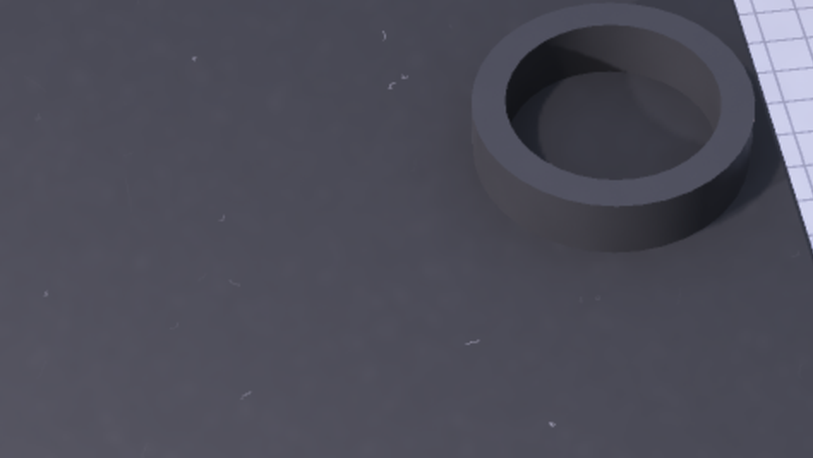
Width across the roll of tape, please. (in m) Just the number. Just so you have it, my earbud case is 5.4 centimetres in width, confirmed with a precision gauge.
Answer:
0.097
